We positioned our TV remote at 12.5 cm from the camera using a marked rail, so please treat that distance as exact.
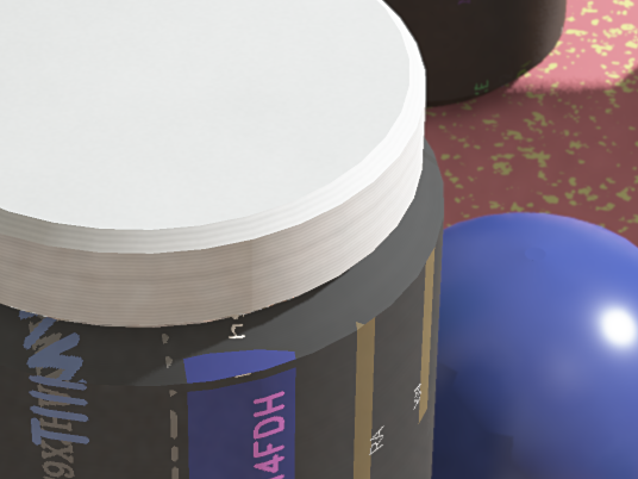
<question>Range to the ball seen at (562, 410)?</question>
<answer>48.2 cm.</answer>
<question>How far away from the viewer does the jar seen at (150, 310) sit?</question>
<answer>36.1 cm.</answer>
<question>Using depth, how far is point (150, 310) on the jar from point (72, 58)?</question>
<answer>4 cm.</answer>
